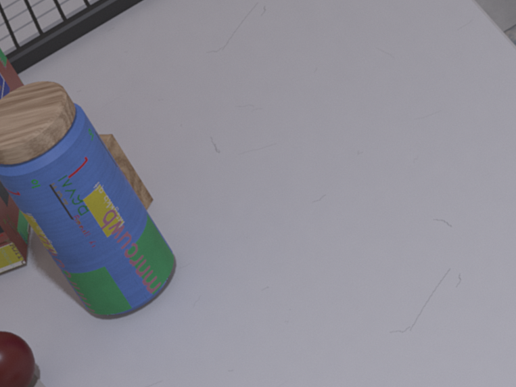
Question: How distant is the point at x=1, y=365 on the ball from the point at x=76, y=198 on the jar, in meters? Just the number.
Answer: 0.11

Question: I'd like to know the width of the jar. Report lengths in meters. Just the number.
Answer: 0.06

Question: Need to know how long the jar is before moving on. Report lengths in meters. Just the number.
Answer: 0.15

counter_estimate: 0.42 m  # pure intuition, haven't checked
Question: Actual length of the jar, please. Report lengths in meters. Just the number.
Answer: 0.15

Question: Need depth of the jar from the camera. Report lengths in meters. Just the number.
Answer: 1.45

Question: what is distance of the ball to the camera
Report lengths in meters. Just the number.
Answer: 1.47

